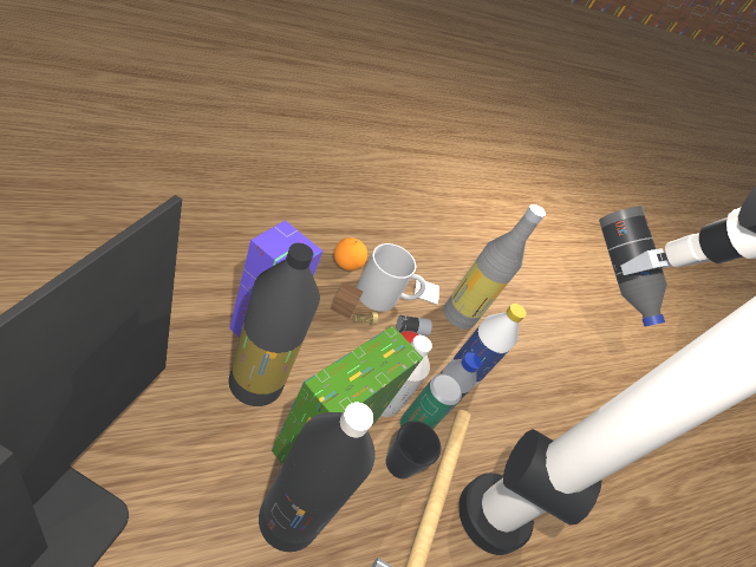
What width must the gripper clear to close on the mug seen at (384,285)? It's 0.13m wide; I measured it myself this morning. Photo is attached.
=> 0.13m
